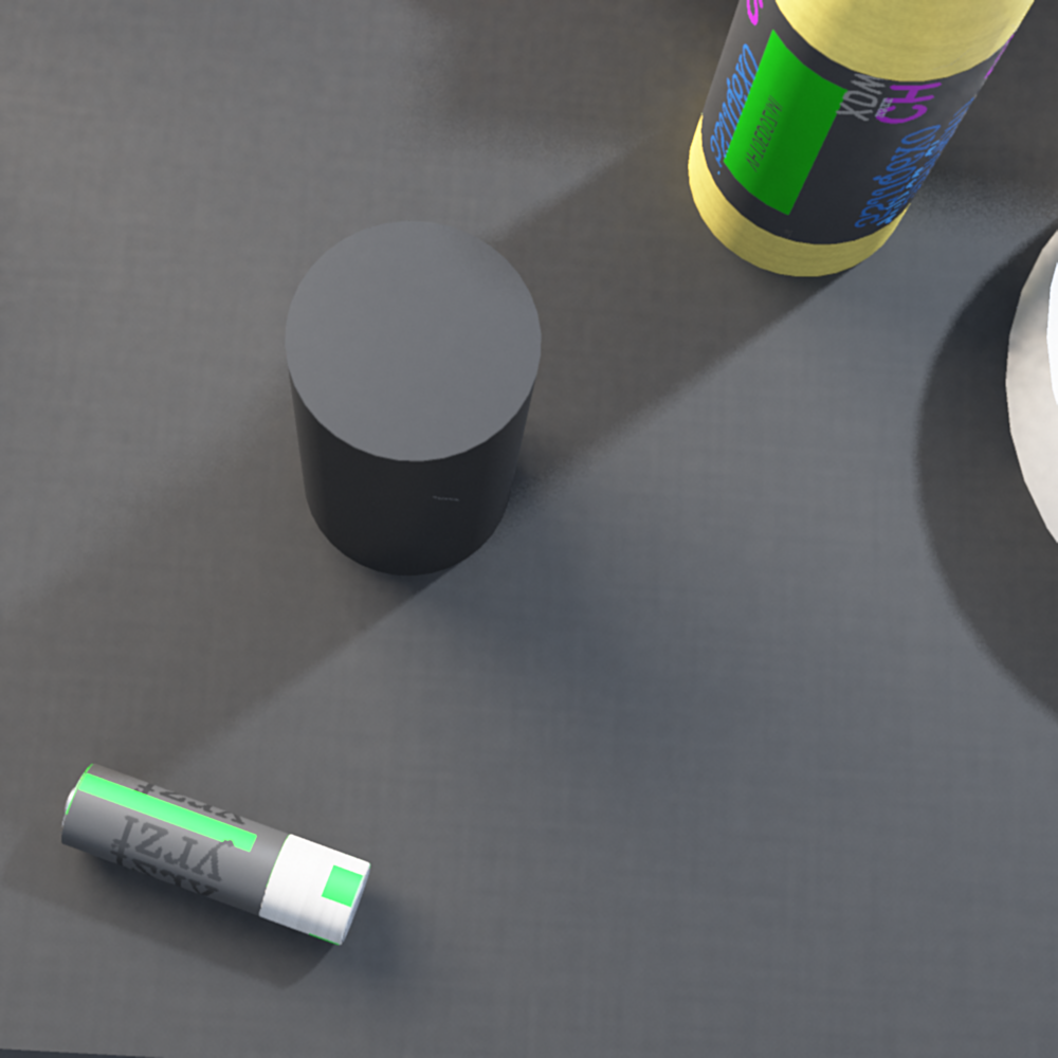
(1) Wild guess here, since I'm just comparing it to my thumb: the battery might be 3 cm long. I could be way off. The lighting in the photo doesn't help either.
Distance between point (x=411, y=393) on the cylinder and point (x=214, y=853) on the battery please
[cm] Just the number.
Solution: 8.8
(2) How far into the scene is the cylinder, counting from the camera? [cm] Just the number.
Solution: 28.8
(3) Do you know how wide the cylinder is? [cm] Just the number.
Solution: 3.7
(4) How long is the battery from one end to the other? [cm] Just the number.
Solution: 5
